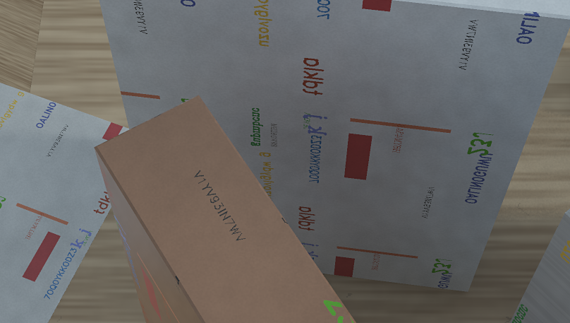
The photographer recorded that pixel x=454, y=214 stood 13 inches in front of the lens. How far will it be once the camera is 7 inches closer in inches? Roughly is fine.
6 inches.
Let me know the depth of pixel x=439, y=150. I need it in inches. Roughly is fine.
12 inches.
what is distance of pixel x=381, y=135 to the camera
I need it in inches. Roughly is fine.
12 inches.
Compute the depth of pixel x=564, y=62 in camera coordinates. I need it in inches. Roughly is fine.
17 inches.
